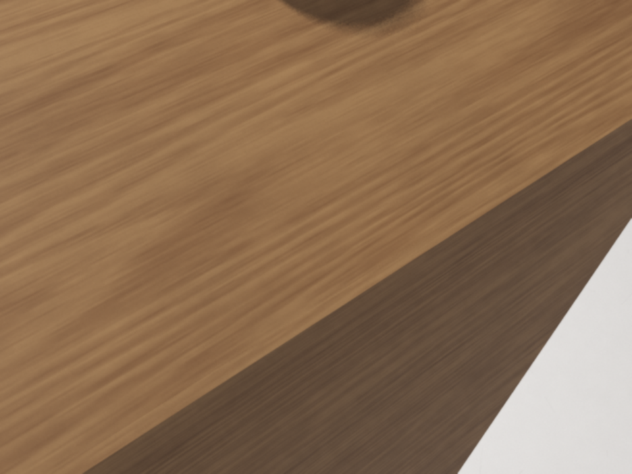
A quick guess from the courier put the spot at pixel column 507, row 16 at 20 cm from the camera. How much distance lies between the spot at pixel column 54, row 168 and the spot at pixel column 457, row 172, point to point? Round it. 12 cm.
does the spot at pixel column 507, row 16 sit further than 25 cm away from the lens Yes.
